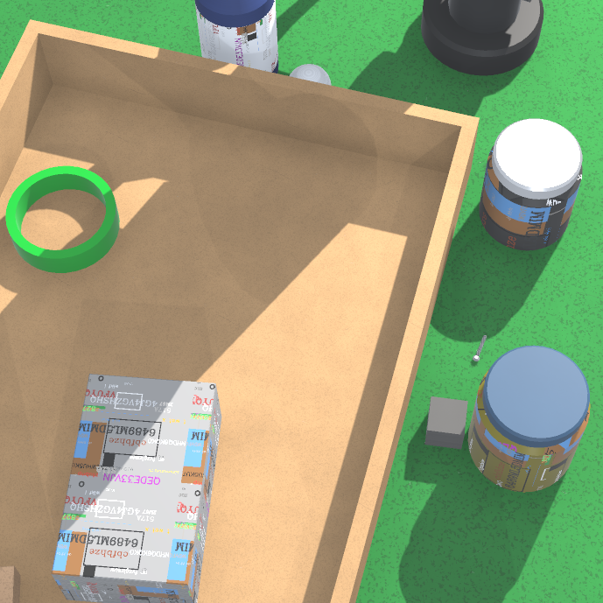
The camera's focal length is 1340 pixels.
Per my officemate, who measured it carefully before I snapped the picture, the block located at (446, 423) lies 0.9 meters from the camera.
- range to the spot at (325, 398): 0.94 meters
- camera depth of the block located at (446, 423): 0.9 meters
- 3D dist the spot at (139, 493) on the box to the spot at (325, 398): 0.16 meters
